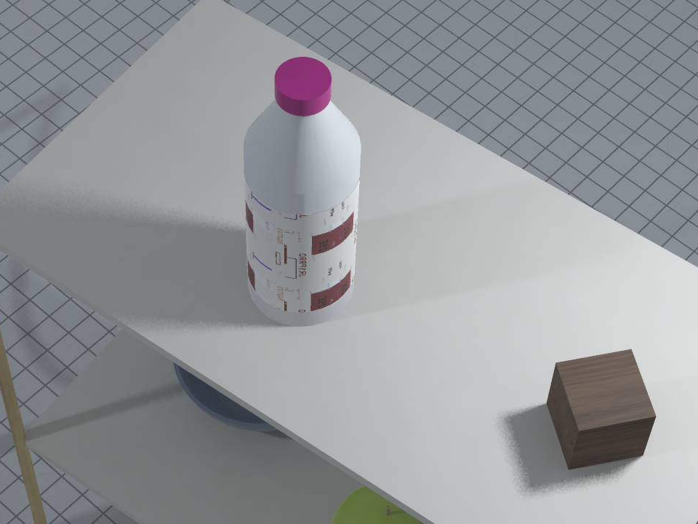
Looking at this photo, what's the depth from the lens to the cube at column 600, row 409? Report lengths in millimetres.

1000 mm.

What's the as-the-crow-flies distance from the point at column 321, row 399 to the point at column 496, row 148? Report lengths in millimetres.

853 mm.

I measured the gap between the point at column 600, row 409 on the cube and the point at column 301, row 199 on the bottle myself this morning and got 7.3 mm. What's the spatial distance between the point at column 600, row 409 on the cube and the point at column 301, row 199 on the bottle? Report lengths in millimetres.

I think there's been a mix-up: it looks like 204 mm, not 7.3 mm.

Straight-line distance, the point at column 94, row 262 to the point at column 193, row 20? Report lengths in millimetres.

207 mm.

